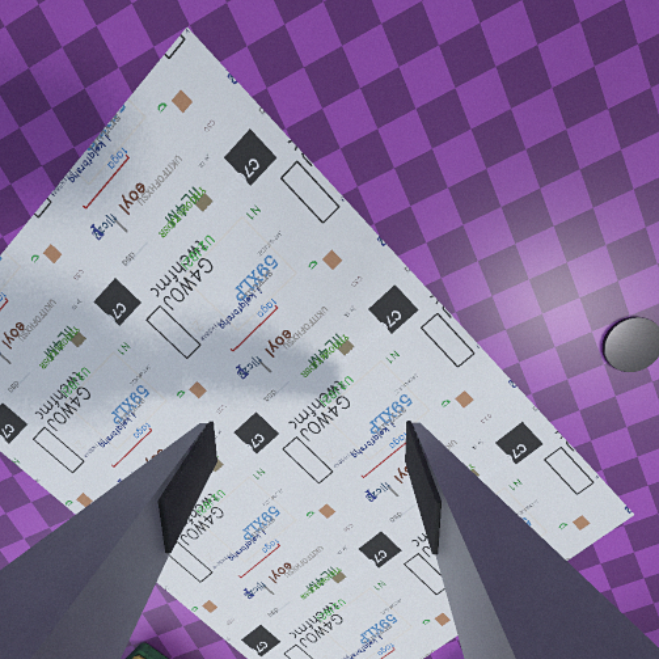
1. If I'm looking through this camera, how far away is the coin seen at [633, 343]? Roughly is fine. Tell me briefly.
It's 16 cm away.
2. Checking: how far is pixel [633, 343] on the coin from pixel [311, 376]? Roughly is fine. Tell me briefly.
Around 14 cm, point to point.
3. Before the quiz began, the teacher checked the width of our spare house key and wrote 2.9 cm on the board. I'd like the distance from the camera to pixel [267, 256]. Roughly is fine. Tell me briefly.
I'd say 16 cm.
